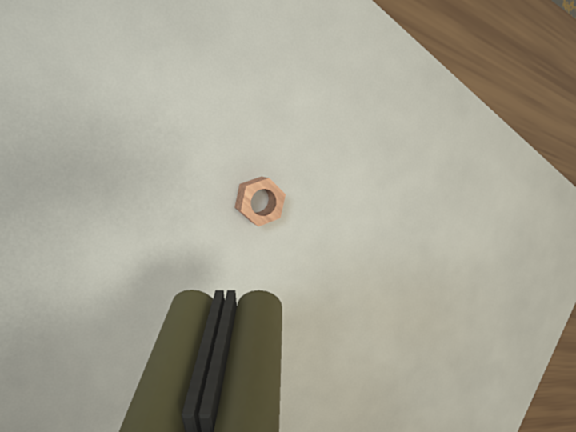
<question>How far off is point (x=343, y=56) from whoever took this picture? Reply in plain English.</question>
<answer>Somewhere near 17.9 centimeters.</answer>
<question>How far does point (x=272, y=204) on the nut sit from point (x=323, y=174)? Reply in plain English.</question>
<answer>Estimated: 3.3 centimeters.</answer>
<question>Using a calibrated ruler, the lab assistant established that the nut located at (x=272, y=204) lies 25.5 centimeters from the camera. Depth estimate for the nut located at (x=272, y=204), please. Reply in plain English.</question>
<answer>From what you told me, 25.5 centimeters.</answer>
